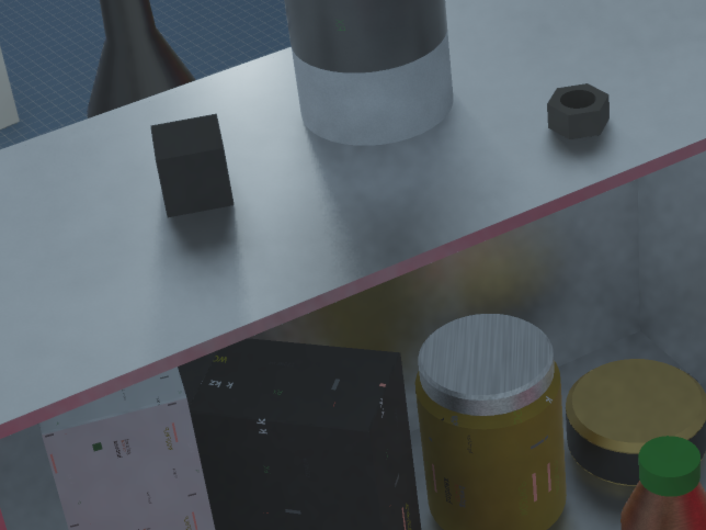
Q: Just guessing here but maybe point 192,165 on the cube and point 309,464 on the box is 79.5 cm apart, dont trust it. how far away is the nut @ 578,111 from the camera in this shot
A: Roughly 80.5 cm from the viewpoint.
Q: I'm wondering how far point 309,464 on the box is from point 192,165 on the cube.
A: roughly 18.7 cm
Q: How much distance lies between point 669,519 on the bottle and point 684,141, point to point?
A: Somewhere around 19.2 cm.
